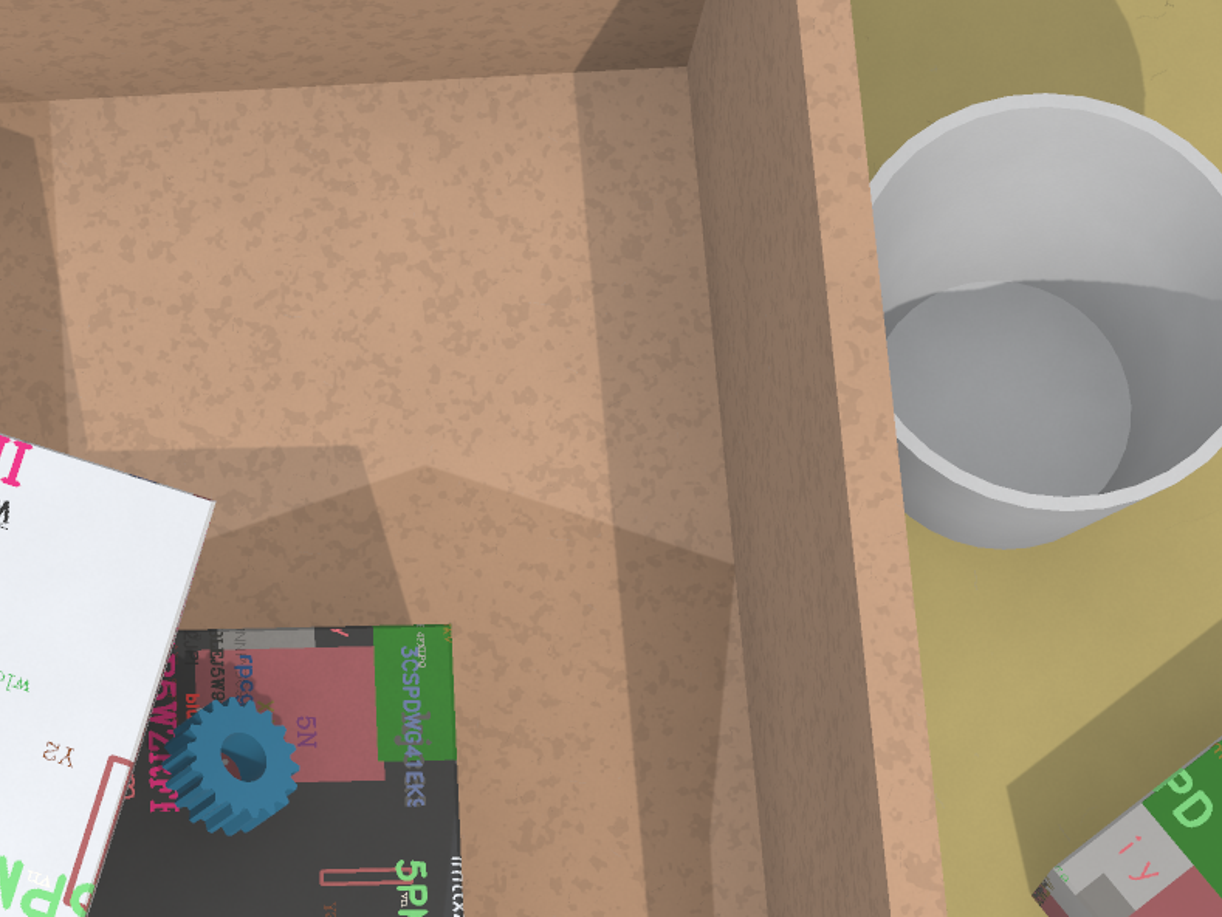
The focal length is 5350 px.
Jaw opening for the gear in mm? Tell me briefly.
The physical width of the gear comes out to 28 mm.
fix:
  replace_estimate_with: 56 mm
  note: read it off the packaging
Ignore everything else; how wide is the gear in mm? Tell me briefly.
For the gear, the width is 56 mm.
